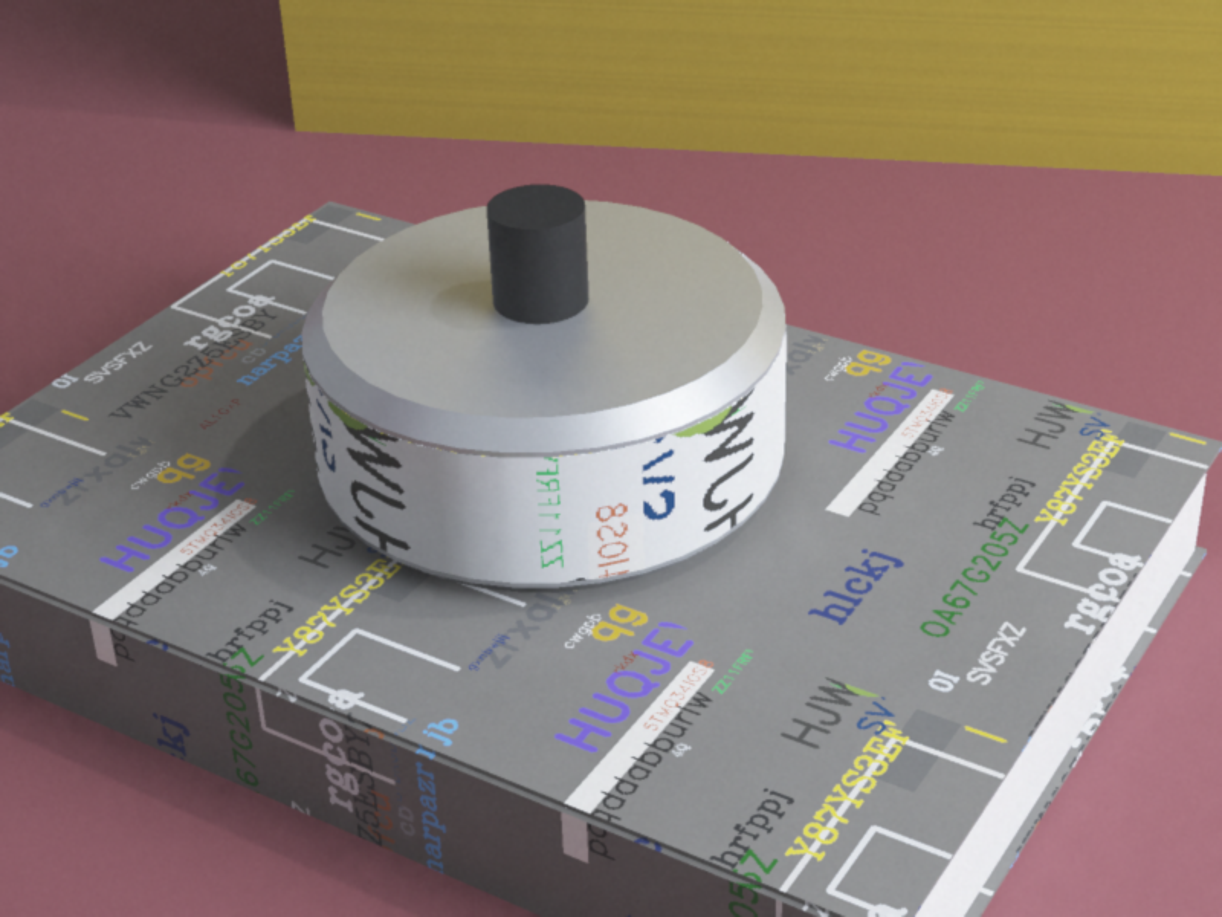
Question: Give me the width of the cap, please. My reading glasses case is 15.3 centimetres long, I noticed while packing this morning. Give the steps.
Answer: Distance from the camera: about 35.7 cm
Opposite edges: (491, 257), (585, 250)
Size in the image = sqrt((585 - 491)^2 + (257 - 250)^2) = 94 px
Focal length: about 2110 px
Actual size = distance from the camera * size in the image / focal length = 35.7 * 94 / 2110 = 1.6 cm
